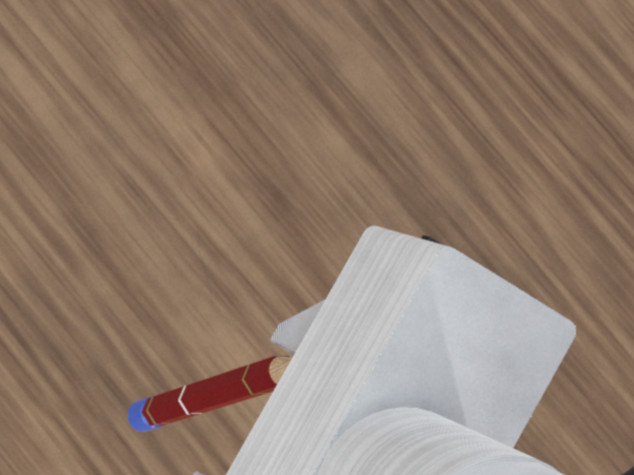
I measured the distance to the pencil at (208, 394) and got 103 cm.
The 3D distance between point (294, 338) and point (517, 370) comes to 13 cm.
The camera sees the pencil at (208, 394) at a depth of 103 cm.
